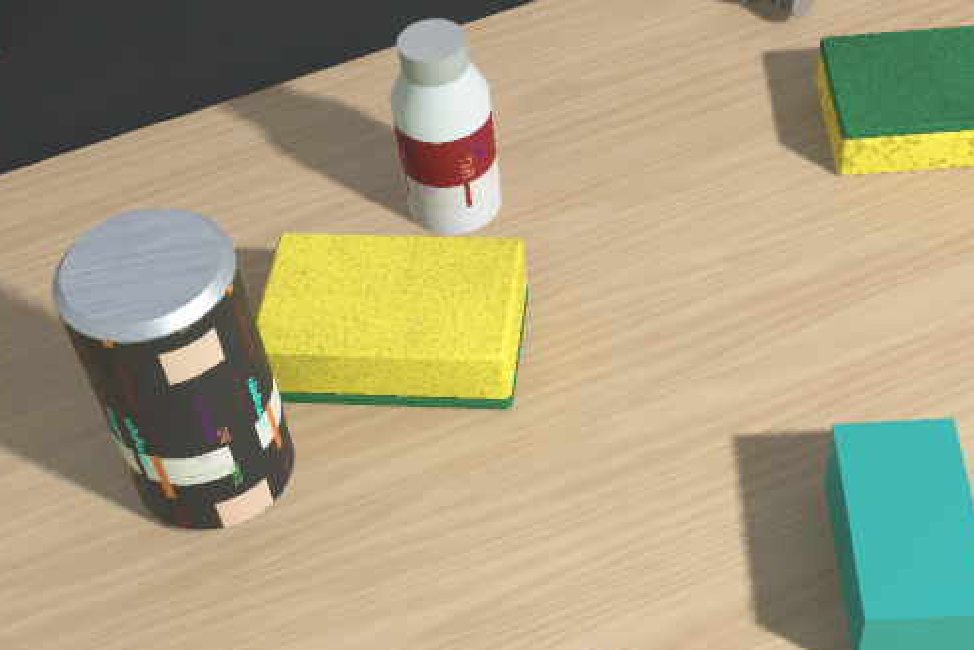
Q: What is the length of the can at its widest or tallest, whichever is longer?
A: roughly 13 centimeters
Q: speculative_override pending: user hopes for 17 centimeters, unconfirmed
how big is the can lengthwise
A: roughly 13 centimeters
